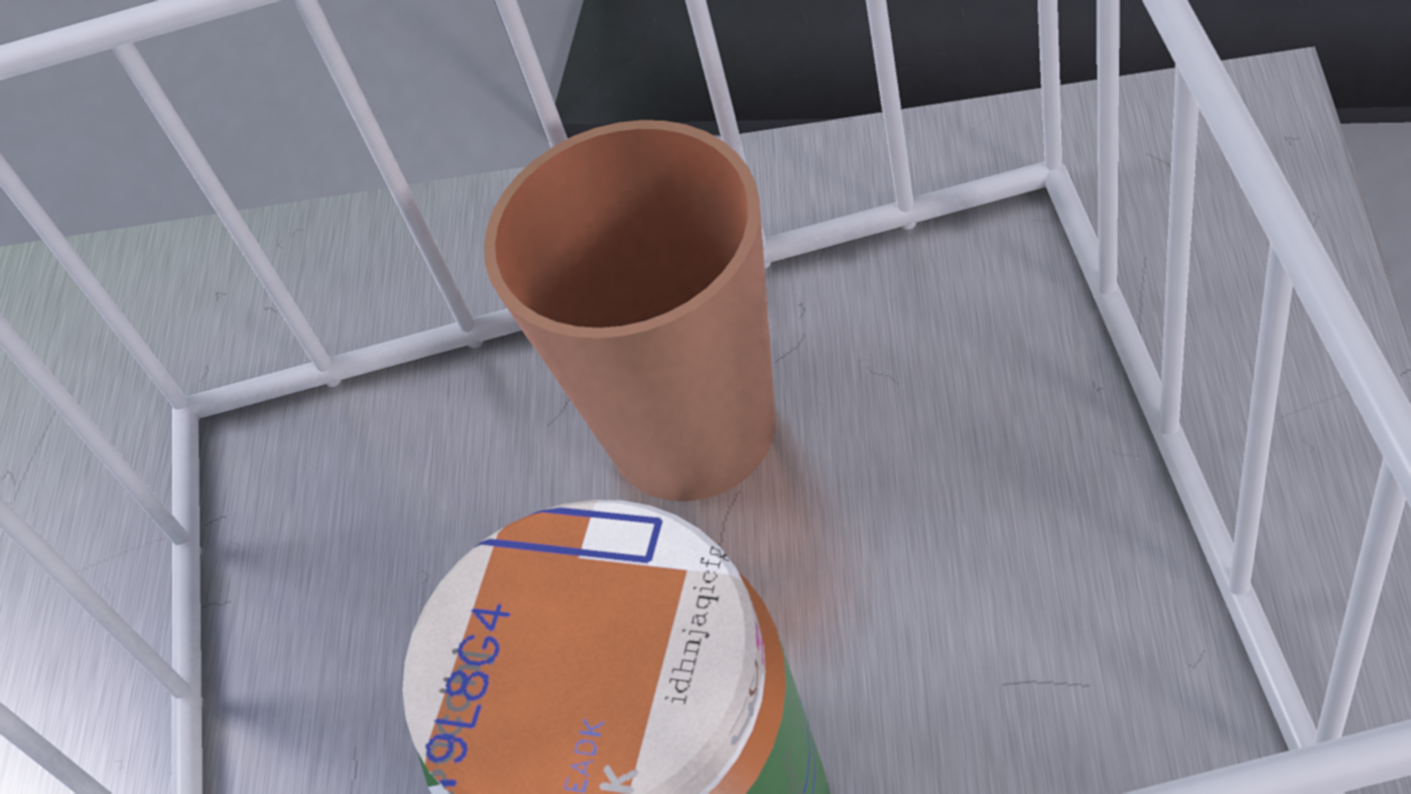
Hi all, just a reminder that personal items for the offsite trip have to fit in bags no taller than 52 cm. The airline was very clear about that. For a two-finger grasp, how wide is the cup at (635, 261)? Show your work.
Depth ~ 42.8 cm
Opposite edges: (555, 377), (761, 235)
Size in the image = sqrt((761 - 555)**2 + (377 - 235)**2) = 250 px
Focal length ~ 1700 px
Actual size = depth * size in the image / focal length = 42.8 * 250 / 1700 = 6.3 cm
